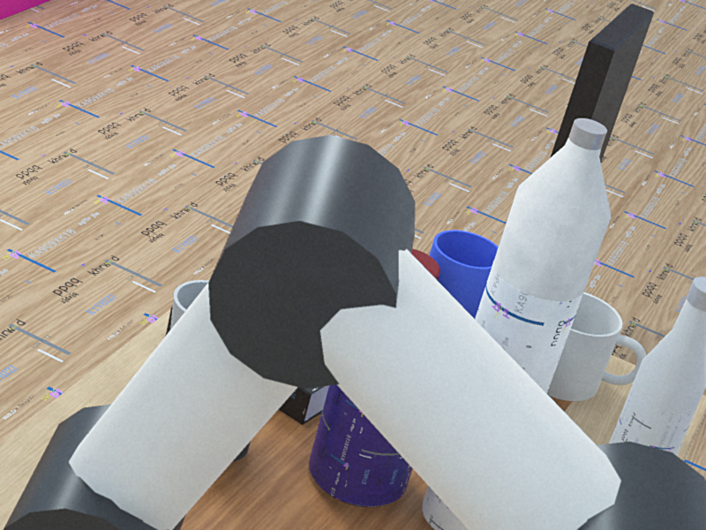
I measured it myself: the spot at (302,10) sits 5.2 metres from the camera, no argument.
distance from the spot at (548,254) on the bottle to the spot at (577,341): 0.2 metres
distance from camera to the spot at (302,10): 5.2 metres
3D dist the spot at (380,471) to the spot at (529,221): 0.3 metres
